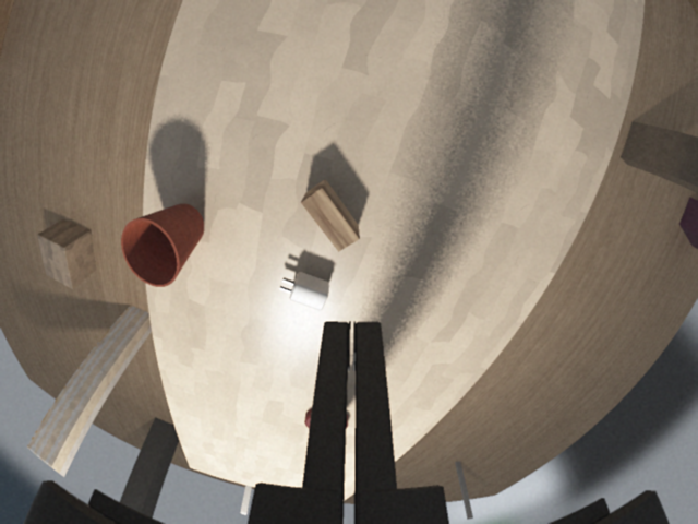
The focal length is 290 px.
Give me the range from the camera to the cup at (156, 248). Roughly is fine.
approximately 0.31 m
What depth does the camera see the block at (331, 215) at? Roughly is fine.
approximately 0.29 m
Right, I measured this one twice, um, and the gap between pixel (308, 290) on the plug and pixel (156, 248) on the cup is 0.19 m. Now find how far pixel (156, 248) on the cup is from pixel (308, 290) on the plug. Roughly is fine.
0.19 m
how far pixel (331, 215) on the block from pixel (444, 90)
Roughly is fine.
approximately 0.18 m
